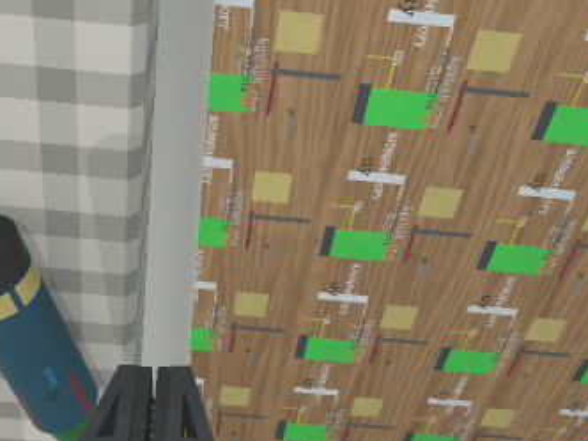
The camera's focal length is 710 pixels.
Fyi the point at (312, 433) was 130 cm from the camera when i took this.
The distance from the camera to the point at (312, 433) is 130 cm.
